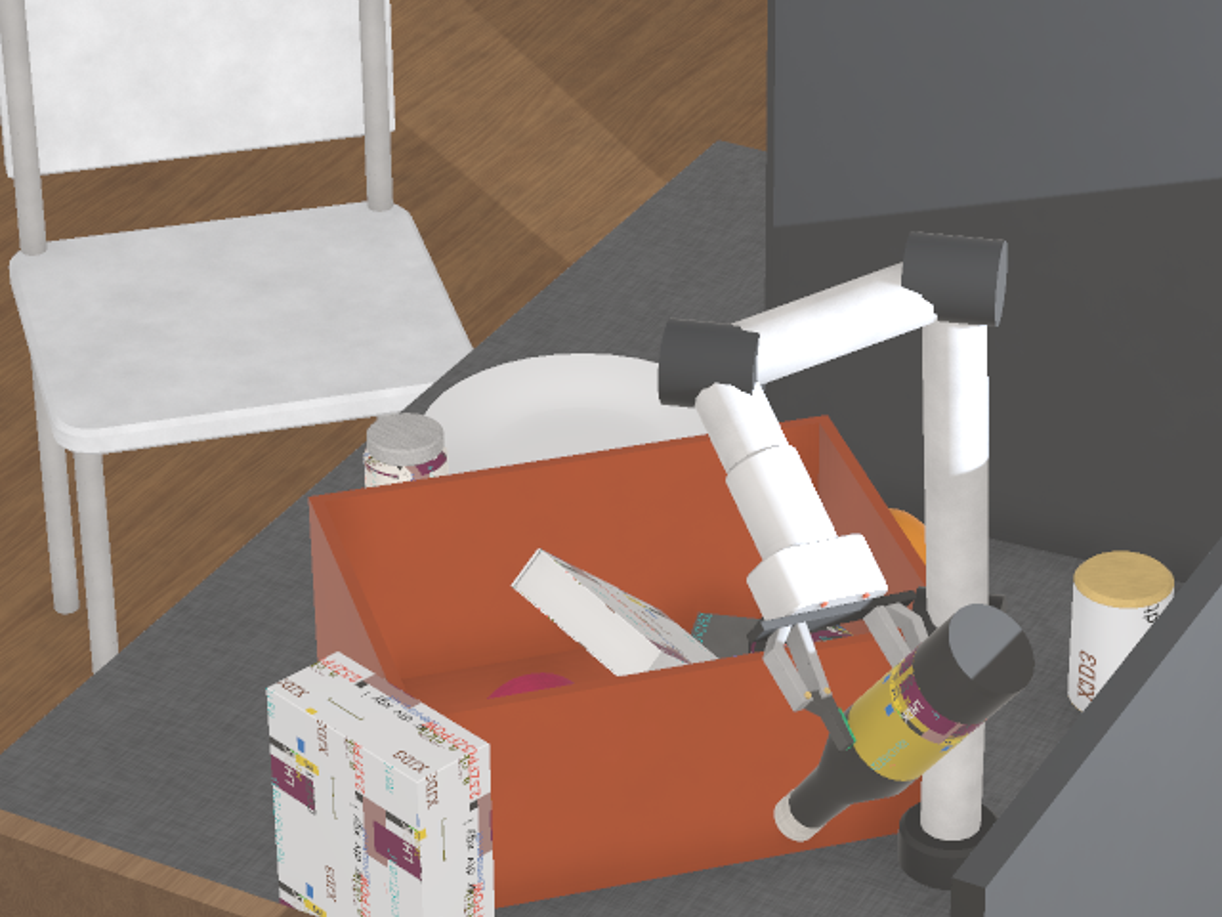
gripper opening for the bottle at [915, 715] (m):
0.06
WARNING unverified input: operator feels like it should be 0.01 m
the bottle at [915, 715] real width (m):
0.06
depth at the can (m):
3.06
